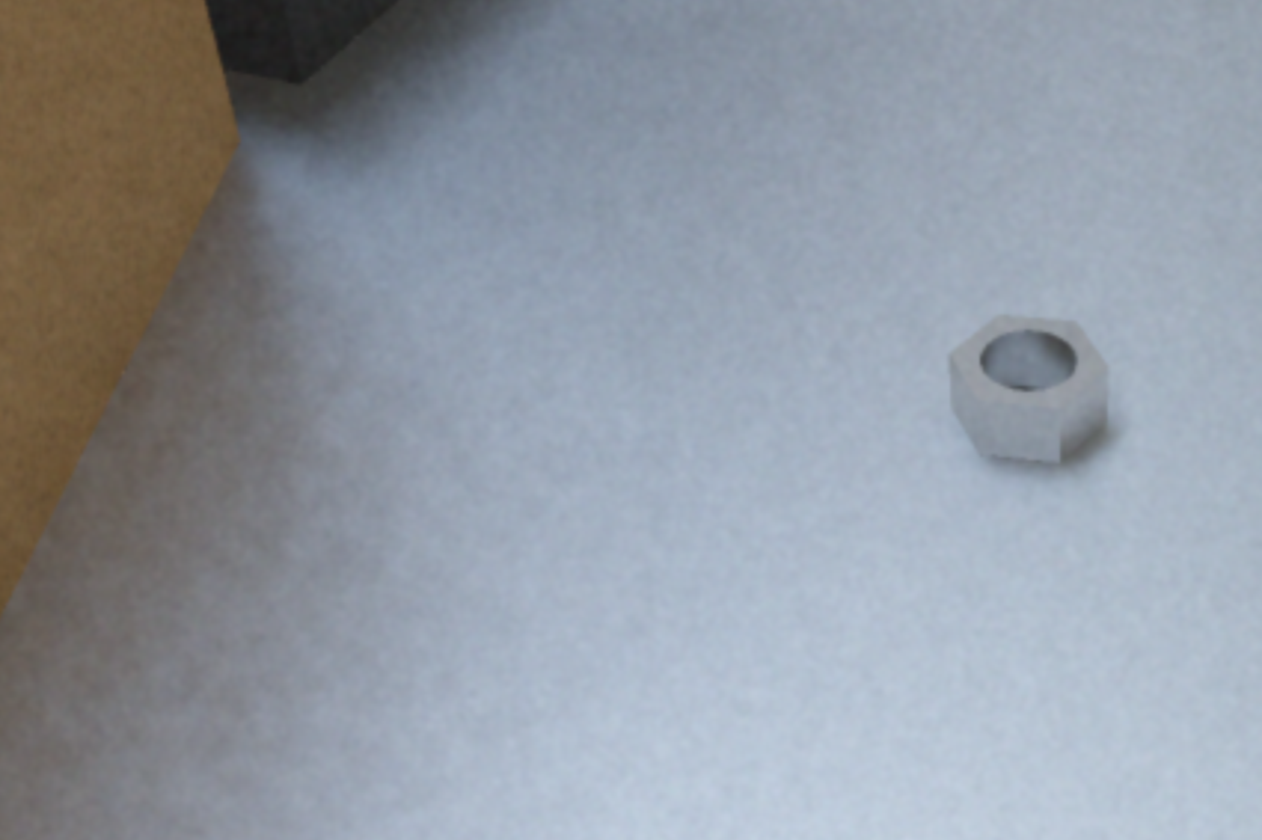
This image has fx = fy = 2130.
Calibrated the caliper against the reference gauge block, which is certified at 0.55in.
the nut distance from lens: 8in
